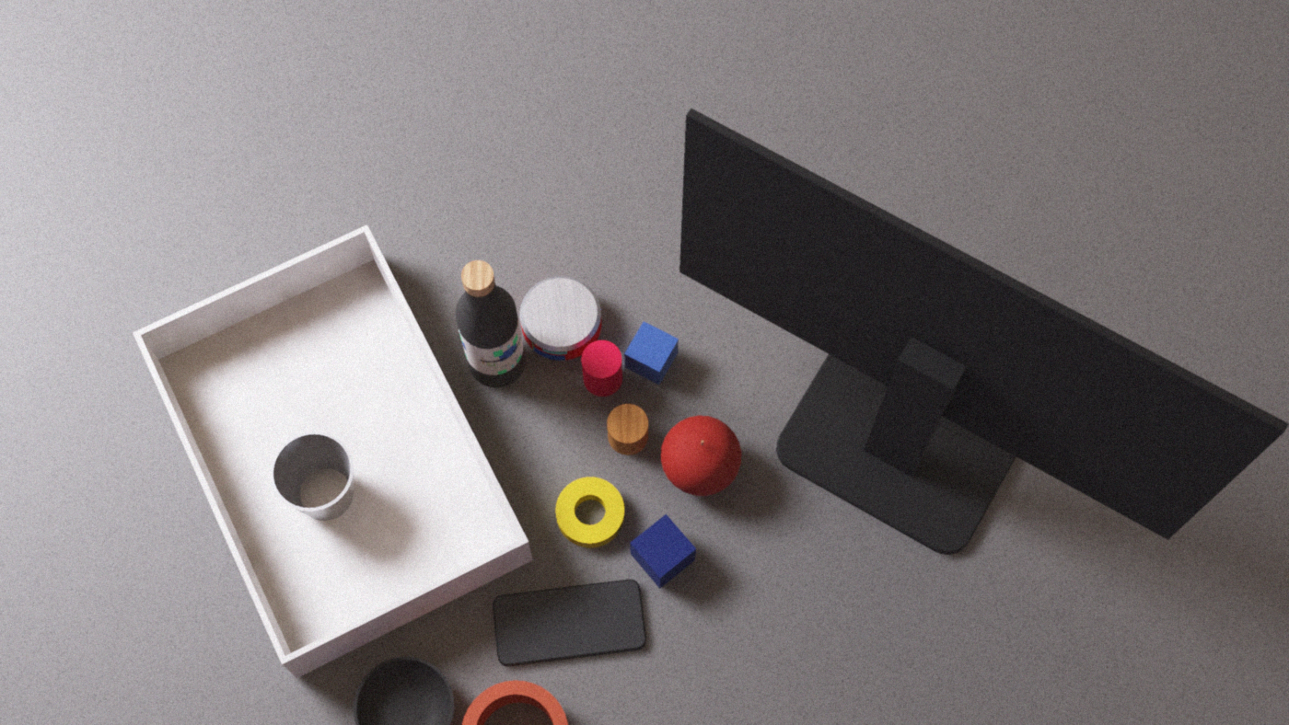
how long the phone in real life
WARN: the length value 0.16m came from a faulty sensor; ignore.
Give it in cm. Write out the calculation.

Distance from the camera ≈ 177.8 cm
Edge pixels: (495, 632), (643, 613)
Size in the image = √((643 − 495)² + (632 − 613)²) = 149 px
Focal length ≈ 1790 px
True size = distance from the camera × size in the image ÷ focal length = 177.8 × 149 ÷ 1790 = 14.8 cm
